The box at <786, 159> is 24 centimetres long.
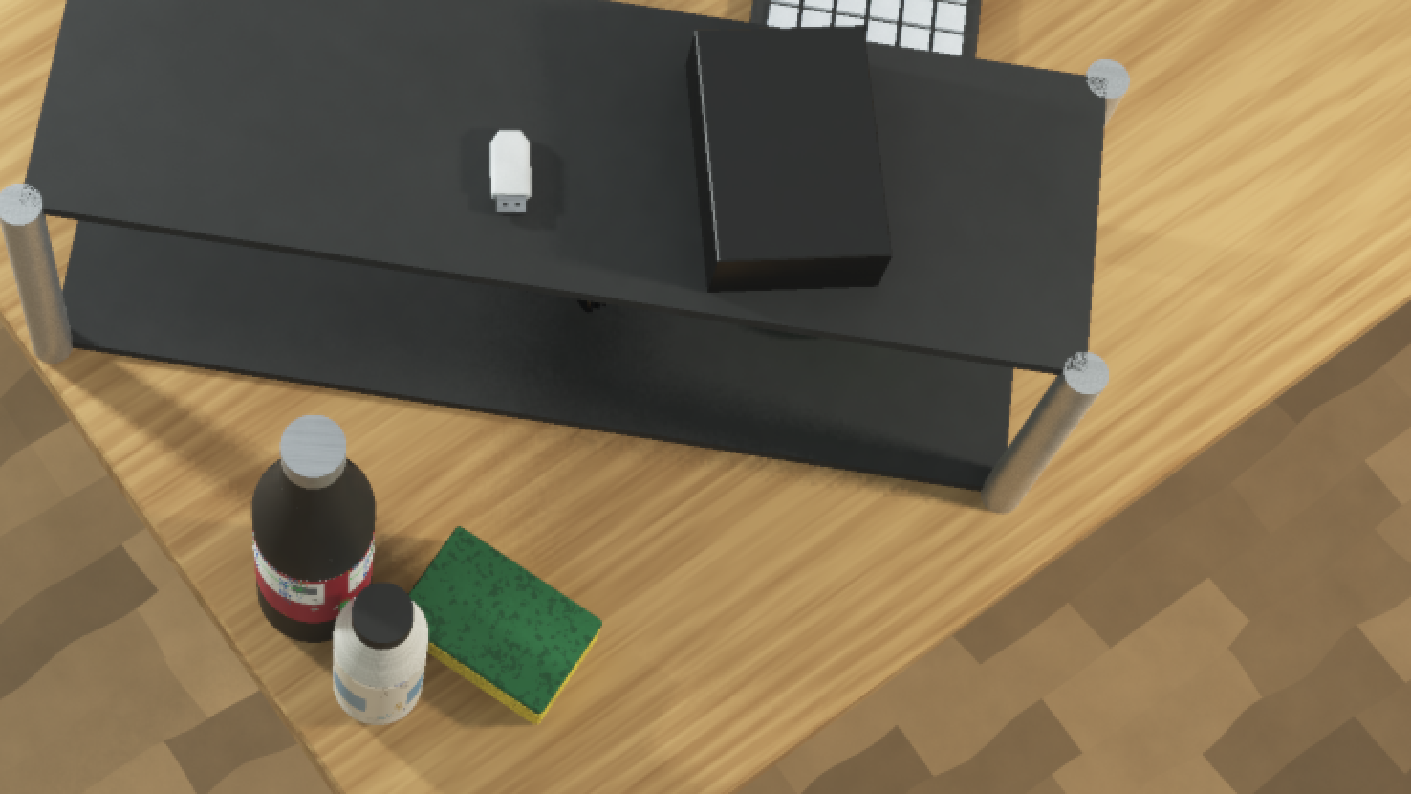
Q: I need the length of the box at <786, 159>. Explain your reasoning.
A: Physical span = 24.0 cm (given)
No estimate is needed, so the answer is 24.0 cm.
